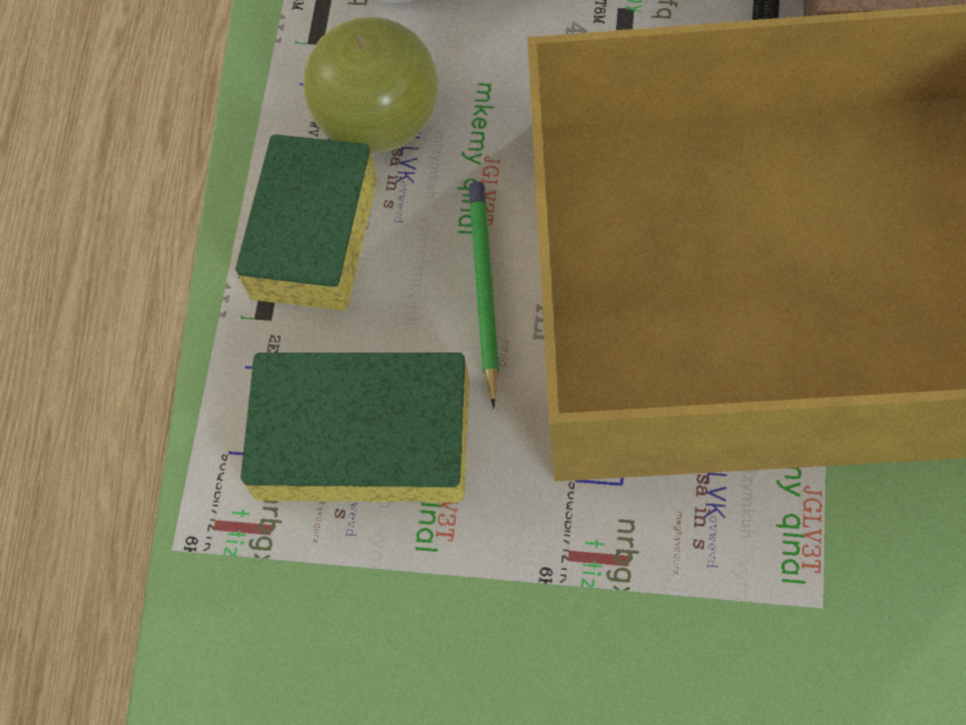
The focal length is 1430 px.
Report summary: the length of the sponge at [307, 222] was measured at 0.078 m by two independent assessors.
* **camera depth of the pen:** 0.654 m
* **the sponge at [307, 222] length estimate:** 0.078 m
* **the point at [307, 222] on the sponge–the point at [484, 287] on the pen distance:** 0.086 m
